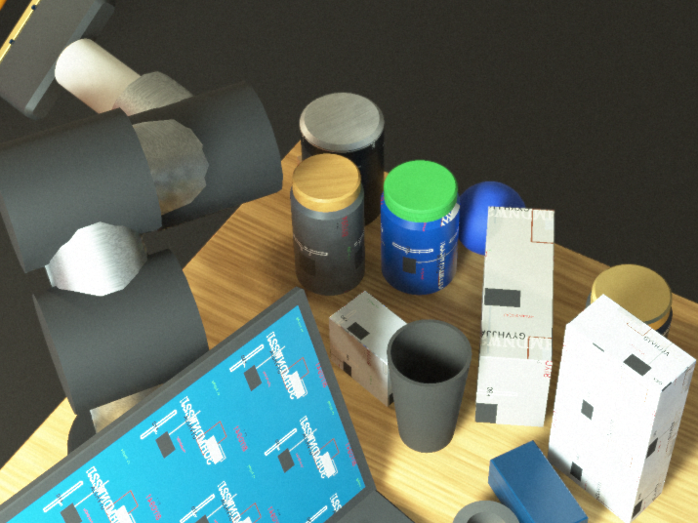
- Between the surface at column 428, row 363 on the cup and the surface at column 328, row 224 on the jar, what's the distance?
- 145mm
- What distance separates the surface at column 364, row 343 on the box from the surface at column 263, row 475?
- 164mm
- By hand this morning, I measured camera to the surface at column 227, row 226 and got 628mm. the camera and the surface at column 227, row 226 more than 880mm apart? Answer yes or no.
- no
